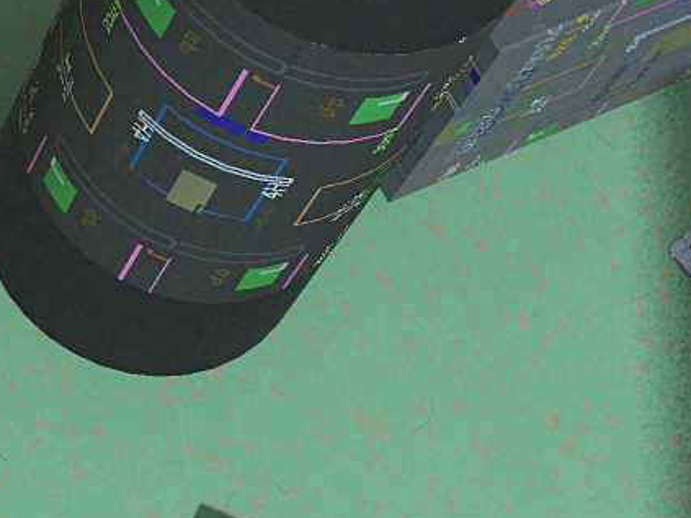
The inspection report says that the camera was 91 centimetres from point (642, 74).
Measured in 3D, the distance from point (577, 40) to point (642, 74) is 7 centimetres.
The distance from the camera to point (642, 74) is 91 centimetres.
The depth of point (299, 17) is 69 centimetres.
